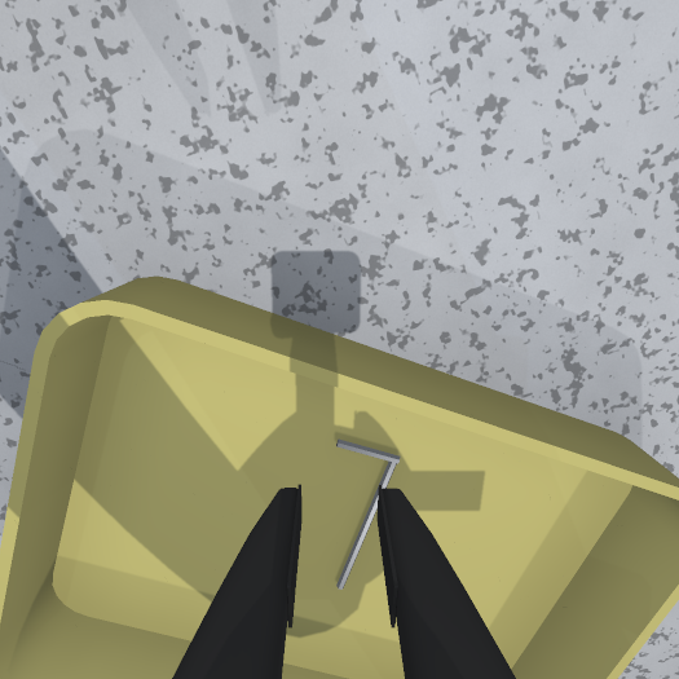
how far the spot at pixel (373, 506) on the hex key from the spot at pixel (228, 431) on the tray About 8 cm, straight-line.
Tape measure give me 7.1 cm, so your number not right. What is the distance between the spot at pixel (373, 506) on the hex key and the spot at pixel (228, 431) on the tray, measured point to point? Using the given value, 7.1 cm.
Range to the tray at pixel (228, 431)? That's 18.5 cm.
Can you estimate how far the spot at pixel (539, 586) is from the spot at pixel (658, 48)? I get 22.6 cm.
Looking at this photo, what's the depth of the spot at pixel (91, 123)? It's 15.1 cm away.
